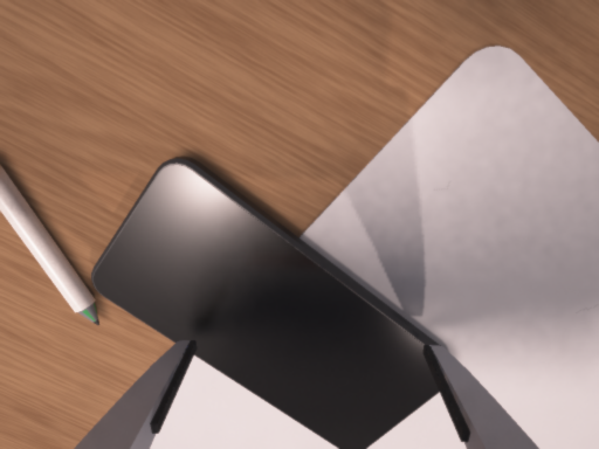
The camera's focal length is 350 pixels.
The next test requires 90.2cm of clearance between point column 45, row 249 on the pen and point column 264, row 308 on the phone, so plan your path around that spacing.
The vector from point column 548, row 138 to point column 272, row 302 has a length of 11.7cm.
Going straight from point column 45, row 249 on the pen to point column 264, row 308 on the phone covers 9.2cm.
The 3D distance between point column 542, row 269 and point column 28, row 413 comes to 25.7cm.
